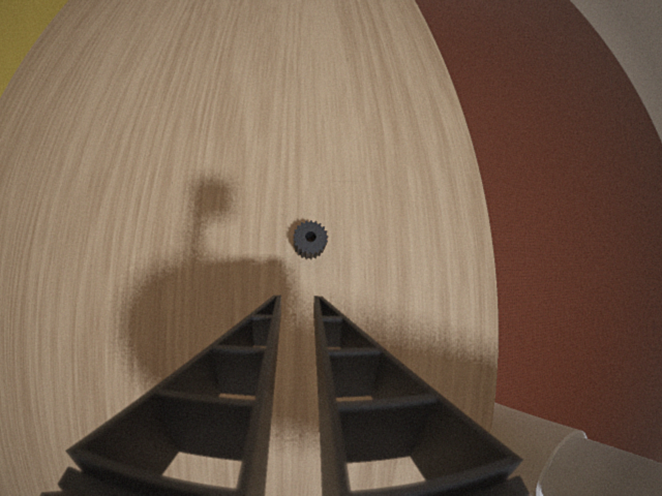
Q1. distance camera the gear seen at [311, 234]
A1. about 0.213 metres

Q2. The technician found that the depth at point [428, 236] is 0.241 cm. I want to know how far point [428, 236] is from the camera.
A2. It looks closer to 0.241 metres, so I'd double-check that 0.241 cm.

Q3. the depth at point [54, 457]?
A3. about 0.142 metres

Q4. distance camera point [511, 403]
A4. about 0.951 metres

